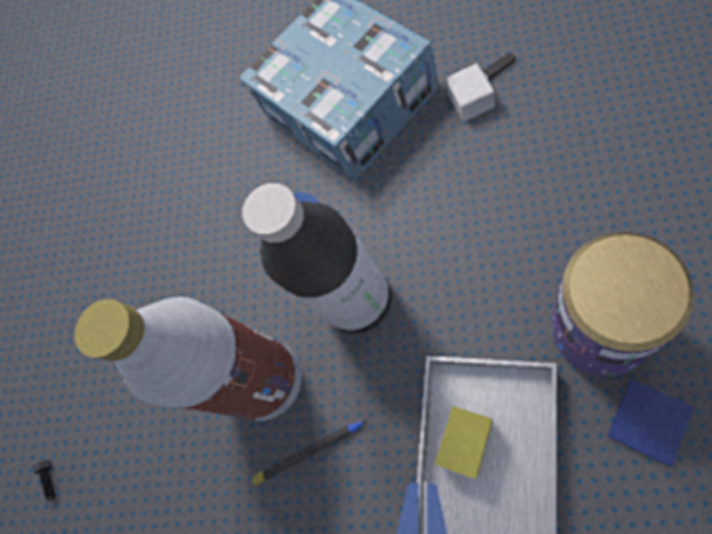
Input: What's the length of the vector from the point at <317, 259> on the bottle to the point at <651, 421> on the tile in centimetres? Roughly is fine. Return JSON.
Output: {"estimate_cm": 26}
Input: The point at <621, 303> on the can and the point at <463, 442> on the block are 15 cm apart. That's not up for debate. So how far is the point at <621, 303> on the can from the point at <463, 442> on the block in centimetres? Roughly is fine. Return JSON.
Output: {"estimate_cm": 15}
